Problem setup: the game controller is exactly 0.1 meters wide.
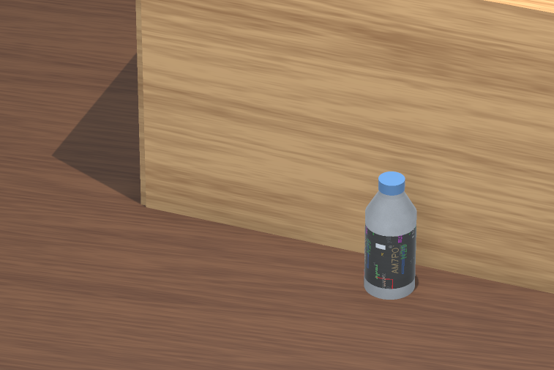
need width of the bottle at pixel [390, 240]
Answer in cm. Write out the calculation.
Depth ≈ 369.5 cm
Edges: (365, 235), (416, 235)
Span in pixels = 416 − 365 = 51 px
Focal length ≈ 3270 px
True span = depth × span in pixels / focal length = 369.5 × 51 / 3270 = 5.8 cm
